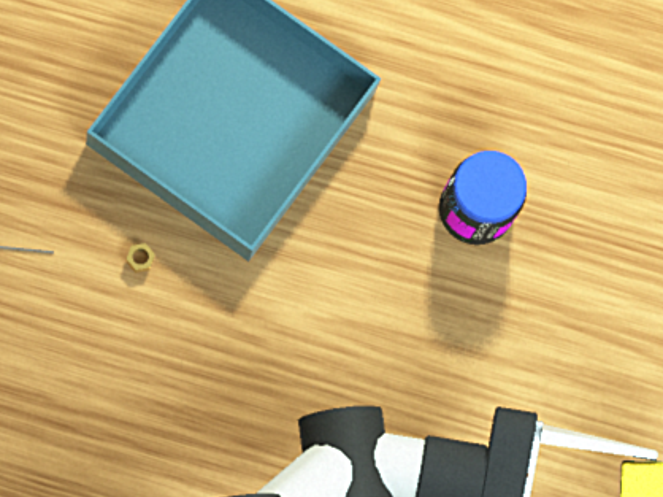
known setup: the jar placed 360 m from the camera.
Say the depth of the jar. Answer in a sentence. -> I think there's been a mix-up: it looks like 2.83 m, not 360 m.
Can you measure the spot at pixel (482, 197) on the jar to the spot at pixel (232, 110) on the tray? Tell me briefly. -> roughly 0.28 m
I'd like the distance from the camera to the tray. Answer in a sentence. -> Its depth is about 2.94 m.
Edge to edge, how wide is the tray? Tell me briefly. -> 0.21 m
